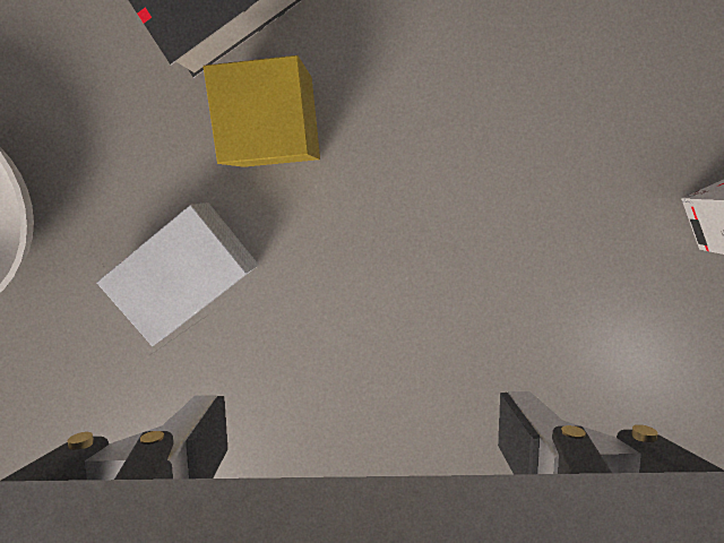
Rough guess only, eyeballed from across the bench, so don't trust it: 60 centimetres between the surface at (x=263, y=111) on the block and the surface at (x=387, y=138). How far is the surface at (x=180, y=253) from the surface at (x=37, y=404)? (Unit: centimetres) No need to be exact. approximately 15 centimetres
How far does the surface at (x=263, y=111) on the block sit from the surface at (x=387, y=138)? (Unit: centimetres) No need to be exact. approximately 7 centimetres
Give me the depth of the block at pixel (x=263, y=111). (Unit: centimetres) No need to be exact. approximately 20 centimetres
